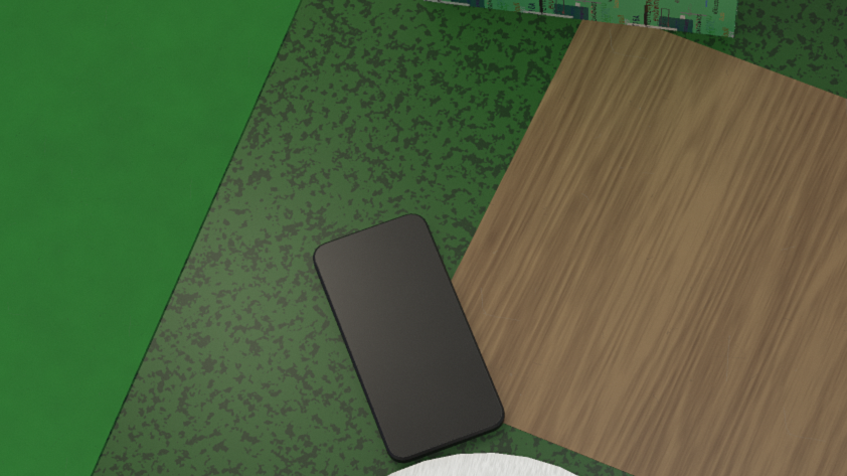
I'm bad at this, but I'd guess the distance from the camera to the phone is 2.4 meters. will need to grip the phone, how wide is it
0.08 meters
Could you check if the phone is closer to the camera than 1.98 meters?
yes
